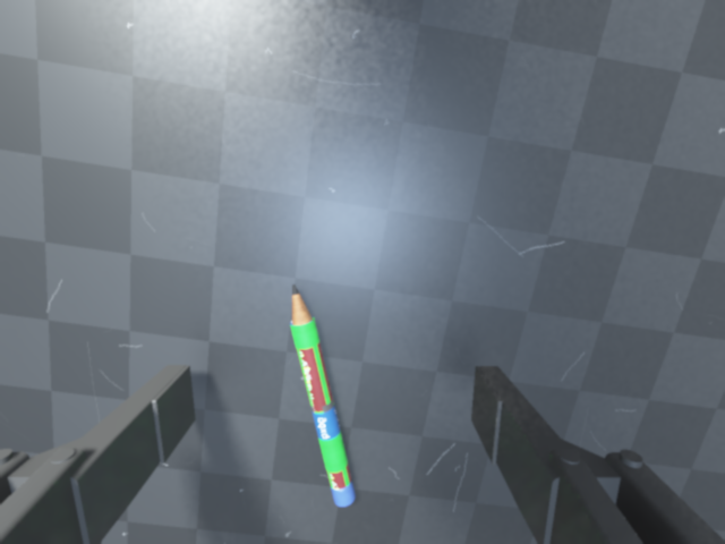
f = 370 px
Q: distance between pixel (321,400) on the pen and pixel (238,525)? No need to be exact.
8 centimeters
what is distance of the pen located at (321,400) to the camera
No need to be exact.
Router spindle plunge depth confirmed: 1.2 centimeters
15 centimeters
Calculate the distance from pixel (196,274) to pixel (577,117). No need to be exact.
15 centimeters
